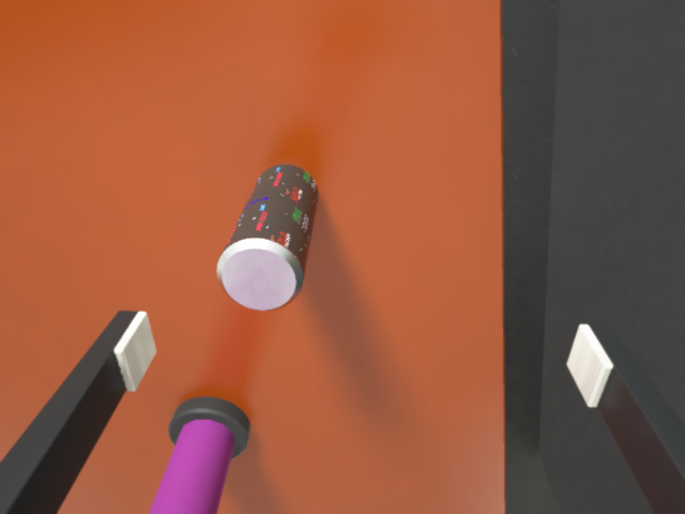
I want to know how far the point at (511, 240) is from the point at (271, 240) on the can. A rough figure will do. 121 centimeters
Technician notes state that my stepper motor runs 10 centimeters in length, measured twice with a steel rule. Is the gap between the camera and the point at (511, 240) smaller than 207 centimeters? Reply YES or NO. YES
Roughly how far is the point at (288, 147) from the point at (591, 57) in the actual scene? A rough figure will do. 84 centimeters
